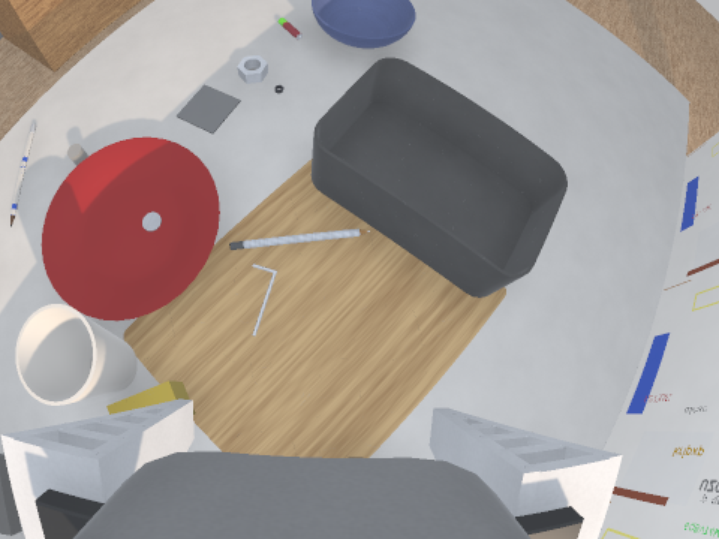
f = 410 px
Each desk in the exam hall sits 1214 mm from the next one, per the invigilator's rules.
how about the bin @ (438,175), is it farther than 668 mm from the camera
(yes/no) No
